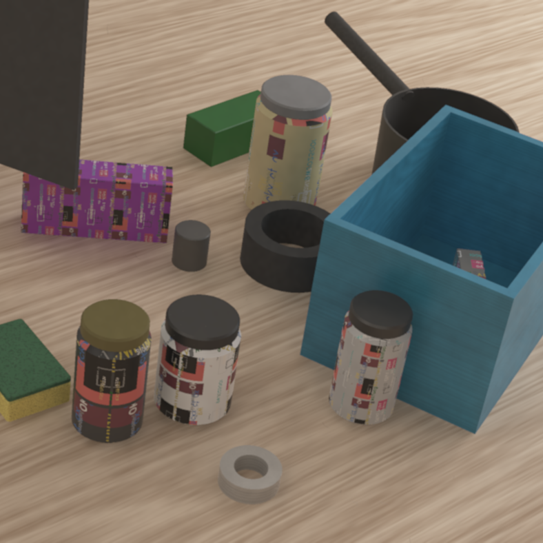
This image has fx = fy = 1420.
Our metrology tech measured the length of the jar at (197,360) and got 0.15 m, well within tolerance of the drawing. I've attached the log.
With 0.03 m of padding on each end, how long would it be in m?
0.21
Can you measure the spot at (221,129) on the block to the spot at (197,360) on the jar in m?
0.58
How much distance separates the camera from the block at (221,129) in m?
2.07
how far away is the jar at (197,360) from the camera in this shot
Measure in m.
1.57
